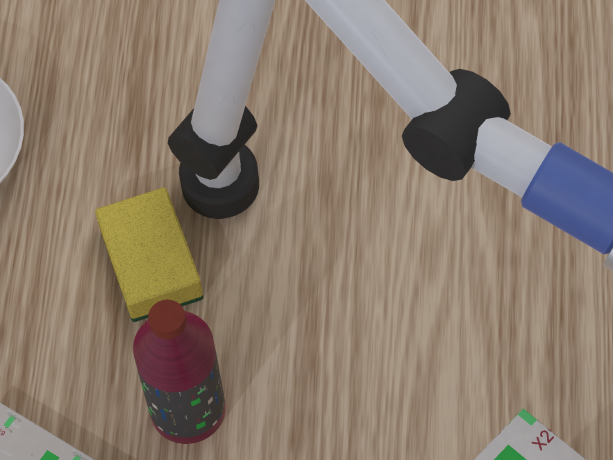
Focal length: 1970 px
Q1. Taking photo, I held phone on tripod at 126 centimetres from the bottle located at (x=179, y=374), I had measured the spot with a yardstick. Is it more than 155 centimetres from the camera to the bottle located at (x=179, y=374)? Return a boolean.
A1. False

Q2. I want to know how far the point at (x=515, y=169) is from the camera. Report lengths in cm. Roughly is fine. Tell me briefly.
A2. That's 110 centimetres.

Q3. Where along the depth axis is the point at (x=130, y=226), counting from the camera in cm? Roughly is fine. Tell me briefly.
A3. 140 centimetres.

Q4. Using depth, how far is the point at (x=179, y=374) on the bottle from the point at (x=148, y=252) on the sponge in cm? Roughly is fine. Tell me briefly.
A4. 16 centimetres

